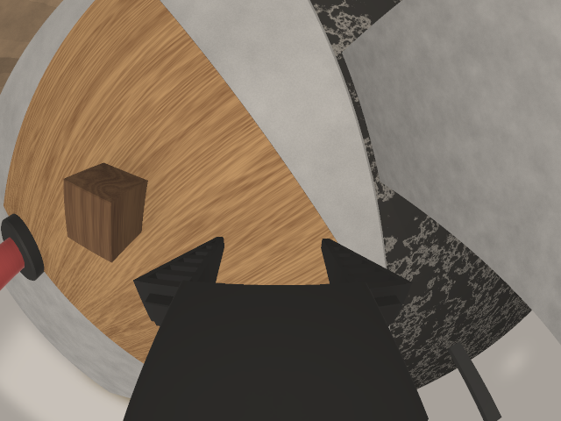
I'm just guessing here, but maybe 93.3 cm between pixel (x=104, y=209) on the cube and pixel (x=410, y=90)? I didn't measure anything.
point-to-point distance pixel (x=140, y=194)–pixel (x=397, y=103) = 73.3 cm.
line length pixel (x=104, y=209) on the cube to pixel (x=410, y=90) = 68.6 cm.
